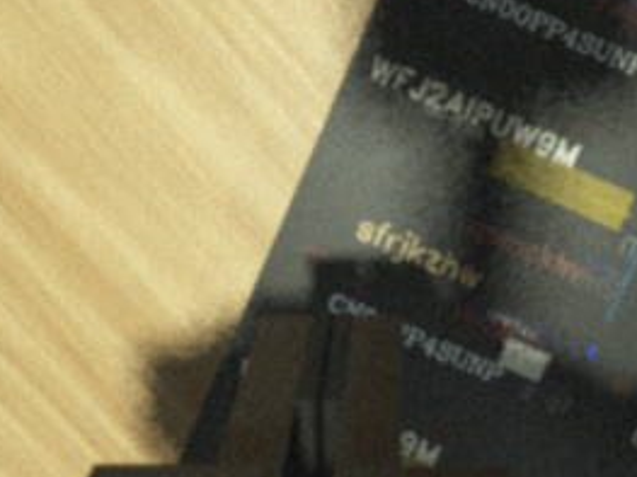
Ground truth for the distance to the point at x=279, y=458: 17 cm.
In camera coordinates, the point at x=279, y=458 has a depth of 17 cm.
